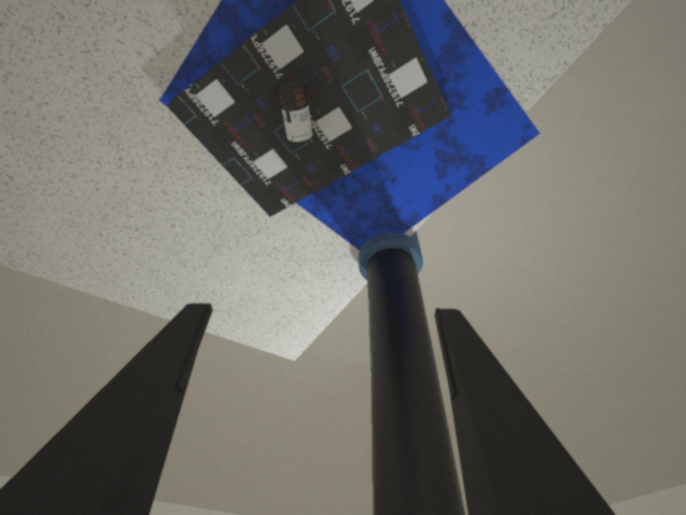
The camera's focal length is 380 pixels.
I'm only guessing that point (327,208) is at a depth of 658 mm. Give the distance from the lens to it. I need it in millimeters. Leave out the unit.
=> 487
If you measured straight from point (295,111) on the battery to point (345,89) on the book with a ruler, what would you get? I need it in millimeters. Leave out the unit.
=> 56
